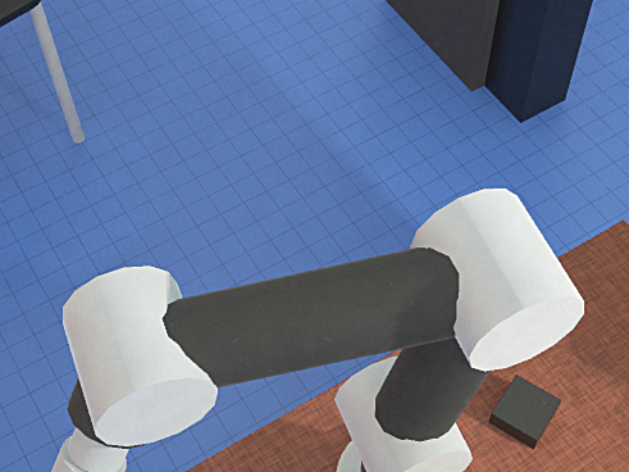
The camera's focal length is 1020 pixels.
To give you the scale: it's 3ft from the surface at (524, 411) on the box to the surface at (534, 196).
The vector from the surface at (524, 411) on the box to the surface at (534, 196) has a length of 3ft.
